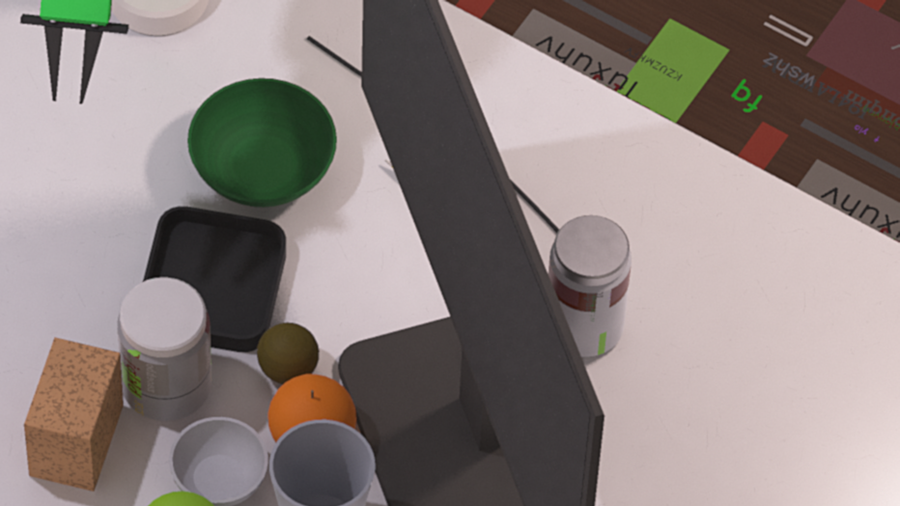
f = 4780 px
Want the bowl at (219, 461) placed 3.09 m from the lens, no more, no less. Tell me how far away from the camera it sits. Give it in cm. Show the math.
Actual span ≈ 8.2 cm
Edges: (176, 438), (262, 480)
Span in pixels = √((262 - 176)² + (480 - 438)²) = 96 px
Depth = focal length · actual span / span in pixels = 4780 · 8.2 / 96 = 408.3 cm
